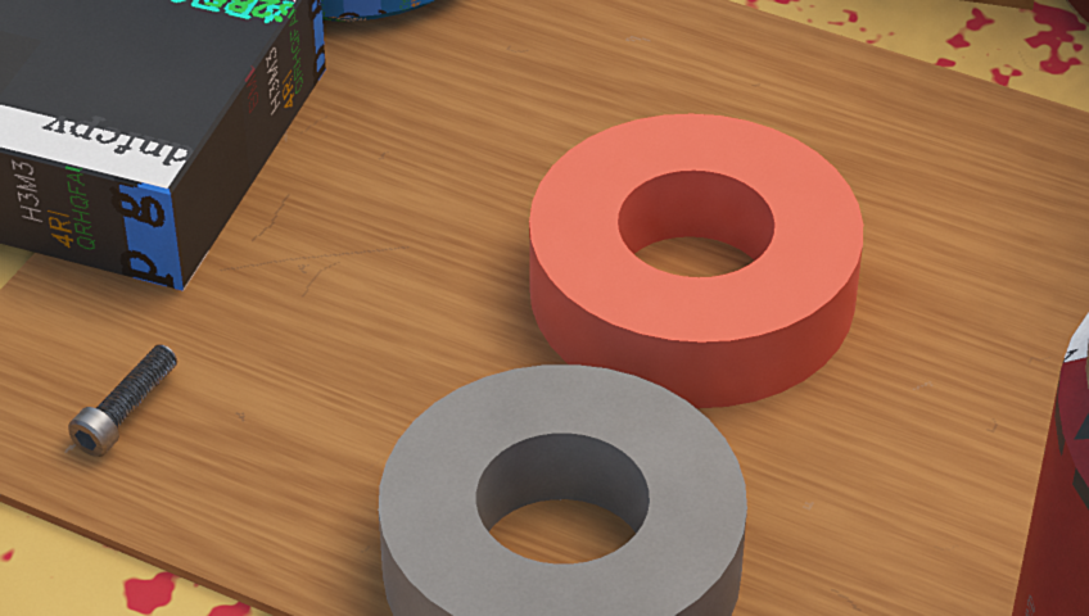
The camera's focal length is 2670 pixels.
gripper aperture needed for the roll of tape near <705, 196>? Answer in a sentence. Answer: The span of the roll of tape near <705, 196> from edge to edge is 6.6 cm.
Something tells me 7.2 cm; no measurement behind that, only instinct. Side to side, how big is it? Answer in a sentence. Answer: The physical width of the roll of tape near <705, 196> comes out to 6.6 cm.
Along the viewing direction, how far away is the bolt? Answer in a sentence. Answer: The depth of the bolt is 52.4 cm.
